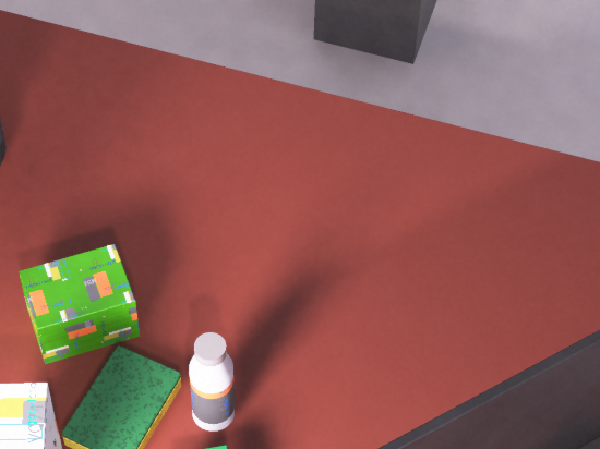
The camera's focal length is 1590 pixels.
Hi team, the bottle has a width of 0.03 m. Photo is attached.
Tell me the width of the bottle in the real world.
The answer is 0.03 m.

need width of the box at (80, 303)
0.07 m

